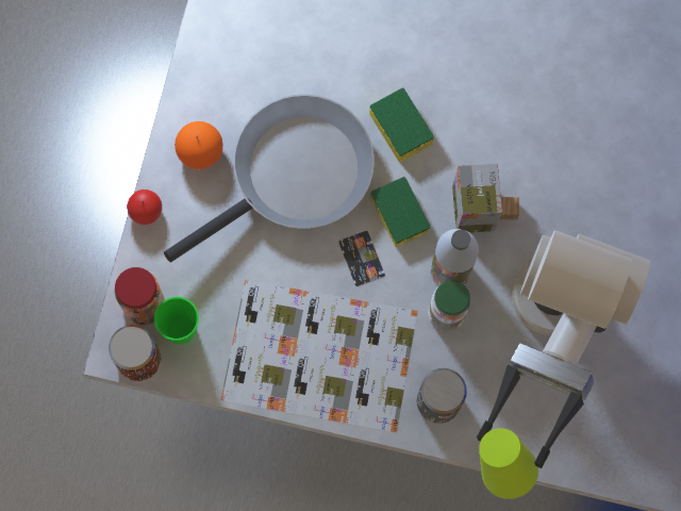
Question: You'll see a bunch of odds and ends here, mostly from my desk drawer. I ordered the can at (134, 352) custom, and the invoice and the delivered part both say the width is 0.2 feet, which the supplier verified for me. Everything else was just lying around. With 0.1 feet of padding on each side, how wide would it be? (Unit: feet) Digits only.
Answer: 0.4

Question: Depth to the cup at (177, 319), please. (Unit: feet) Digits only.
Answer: 7.3

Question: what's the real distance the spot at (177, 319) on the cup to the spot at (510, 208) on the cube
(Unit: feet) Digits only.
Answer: 1.7

